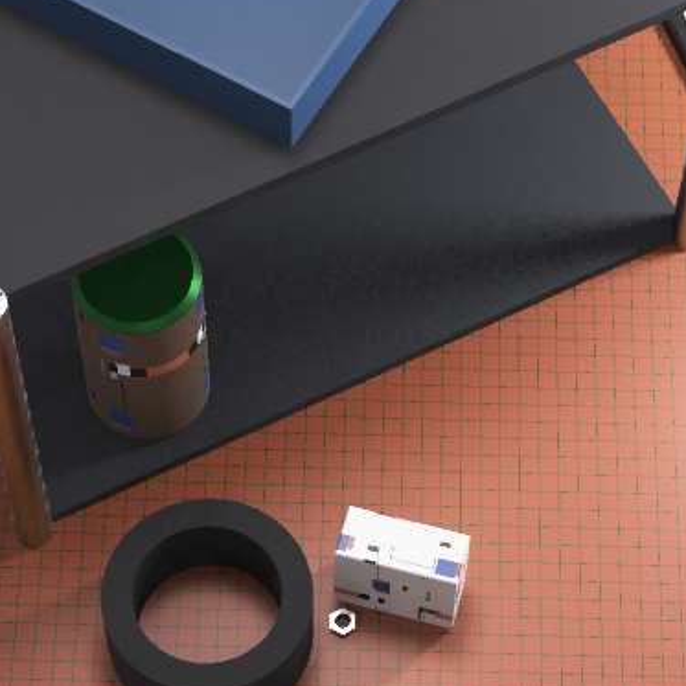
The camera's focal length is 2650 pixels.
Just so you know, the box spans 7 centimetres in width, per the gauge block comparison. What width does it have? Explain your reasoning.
True size = 7.0 cm, as given
So the width is 7.0 cm.
